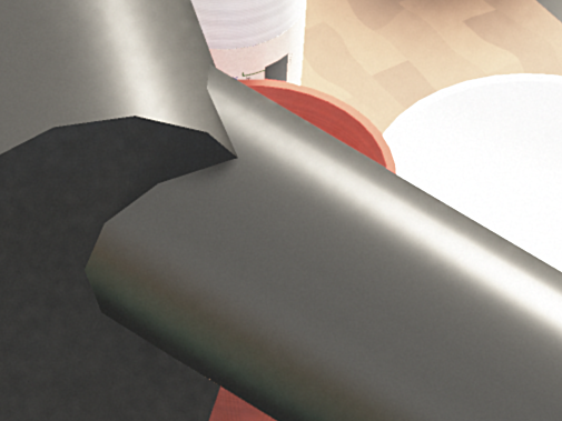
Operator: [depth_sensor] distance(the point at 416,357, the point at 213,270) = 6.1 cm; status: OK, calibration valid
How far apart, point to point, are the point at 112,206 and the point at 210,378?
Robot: ~5.6 cm.
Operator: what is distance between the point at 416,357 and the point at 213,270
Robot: 6.1 cm.
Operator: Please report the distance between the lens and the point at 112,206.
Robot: ~112.1 cm.
